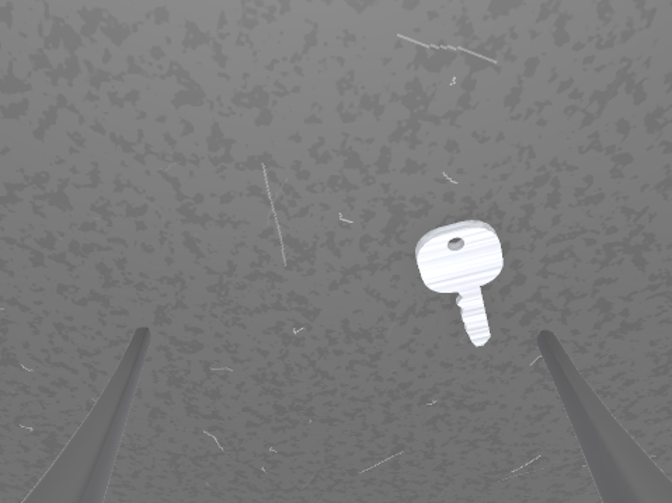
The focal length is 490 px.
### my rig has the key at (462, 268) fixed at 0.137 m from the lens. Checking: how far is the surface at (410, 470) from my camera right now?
0.217 m

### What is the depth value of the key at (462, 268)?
0.137 m

